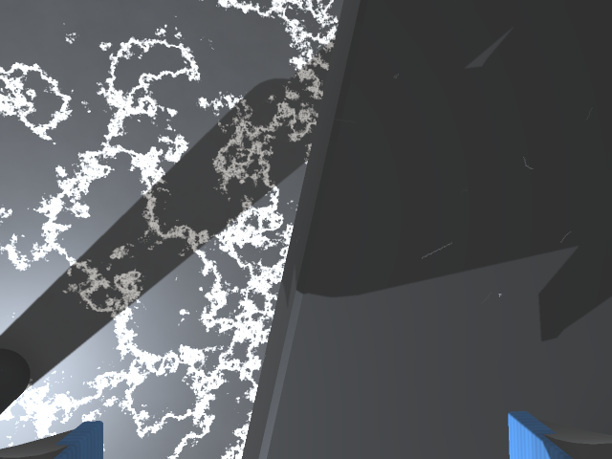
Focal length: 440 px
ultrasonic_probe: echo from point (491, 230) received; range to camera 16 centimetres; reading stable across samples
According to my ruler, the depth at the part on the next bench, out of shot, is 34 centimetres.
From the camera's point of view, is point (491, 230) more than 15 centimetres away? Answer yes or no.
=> Yes
